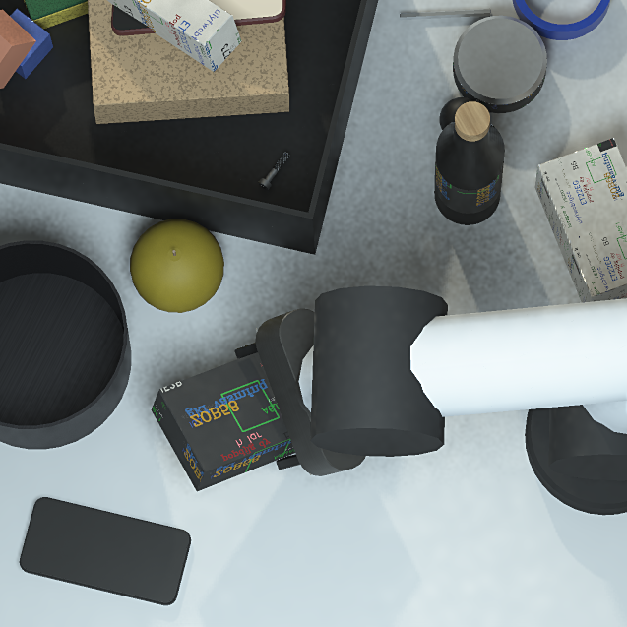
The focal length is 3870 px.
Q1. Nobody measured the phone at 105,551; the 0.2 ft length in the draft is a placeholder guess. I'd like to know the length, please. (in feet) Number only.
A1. 0.5

